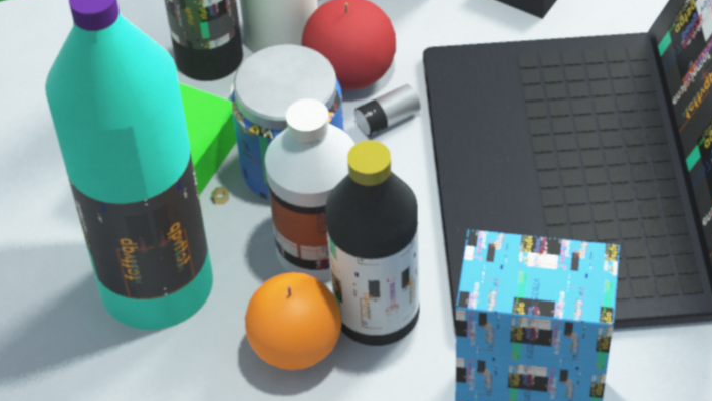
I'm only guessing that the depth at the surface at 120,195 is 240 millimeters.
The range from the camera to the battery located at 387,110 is 1373 millimeters.
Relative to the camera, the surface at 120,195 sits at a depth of 1145 millimeters.
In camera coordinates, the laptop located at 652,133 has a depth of 1359 millimeters.
